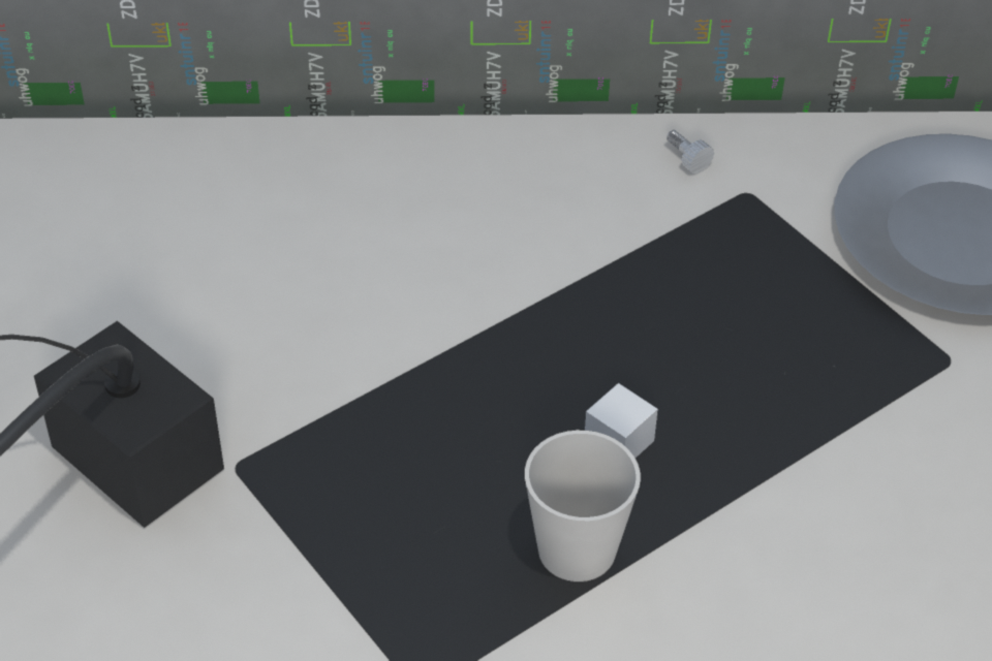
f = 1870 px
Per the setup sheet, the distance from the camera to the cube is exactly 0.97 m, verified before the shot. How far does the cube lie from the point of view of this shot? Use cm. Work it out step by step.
Depth ≈ 97.0 cm, as given
No estimate is needed, so the answer is 97.0 cm.
